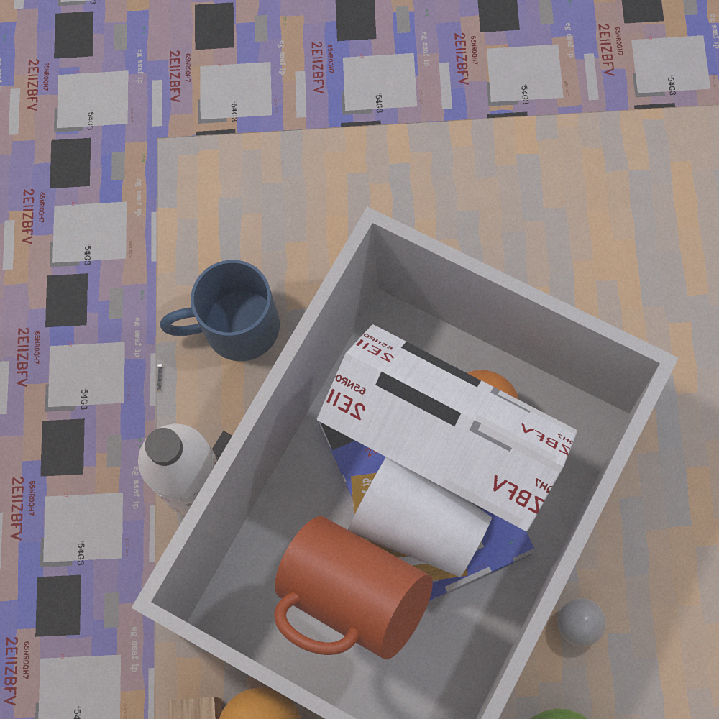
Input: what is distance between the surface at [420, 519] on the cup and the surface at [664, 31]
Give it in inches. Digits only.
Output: 63.9
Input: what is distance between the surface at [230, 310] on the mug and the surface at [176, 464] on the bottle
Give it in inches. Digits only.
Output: 9.6
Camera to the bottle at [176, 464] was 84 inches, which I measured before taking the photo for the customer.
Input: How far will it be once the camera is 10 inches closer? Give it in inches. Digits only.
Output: 74
